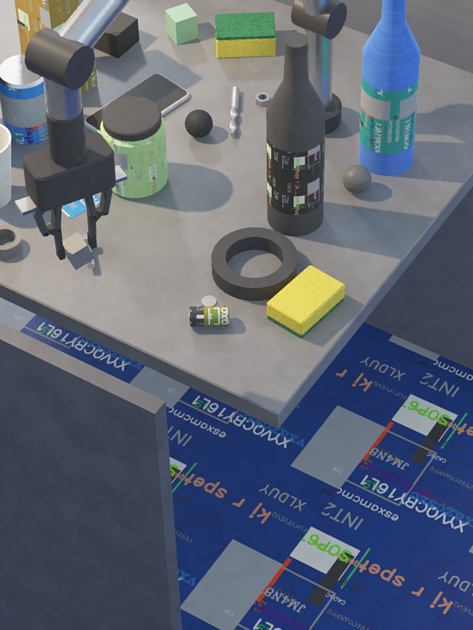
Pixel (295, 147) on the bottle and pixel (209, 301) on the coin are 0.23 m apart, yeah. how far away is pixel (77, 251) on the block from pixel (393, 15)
around 0.53 m

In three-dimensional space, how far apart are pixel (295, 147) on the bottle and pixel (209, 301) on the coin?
0.23 m

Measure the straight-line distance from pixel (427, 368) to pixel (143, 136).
around 1 m

